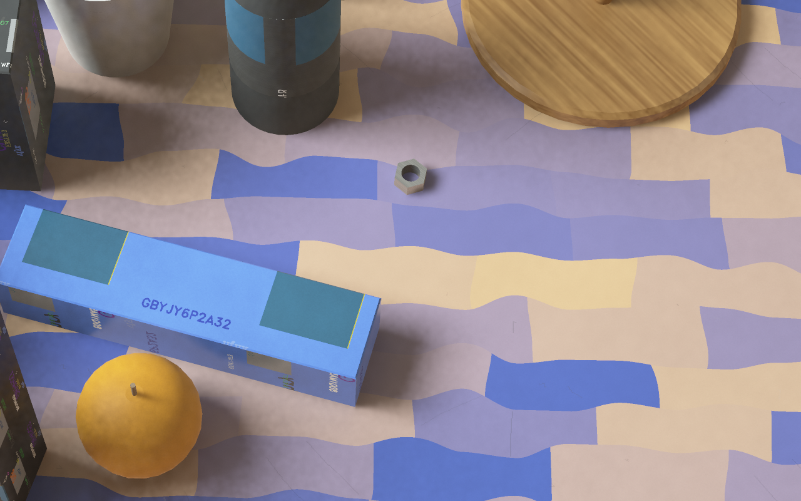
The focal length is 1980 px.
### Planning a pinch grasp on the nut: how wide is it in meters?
0.016

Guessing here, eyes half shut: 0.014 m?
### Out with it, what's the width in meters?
0.016

